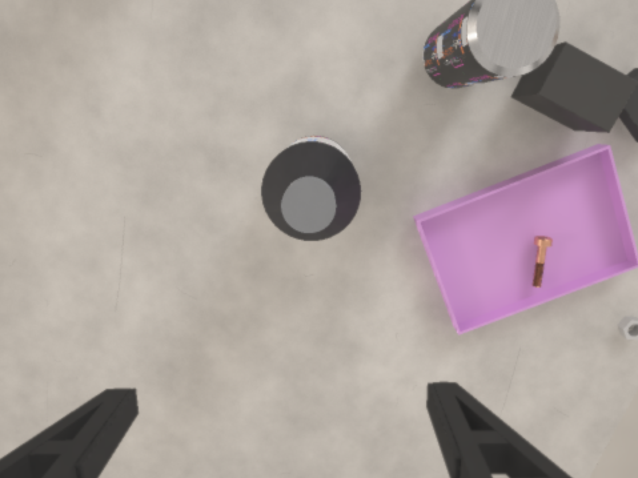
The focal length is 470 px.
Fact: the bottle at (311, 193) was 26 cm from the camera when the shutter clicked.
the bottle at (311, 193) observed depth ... 26 cm
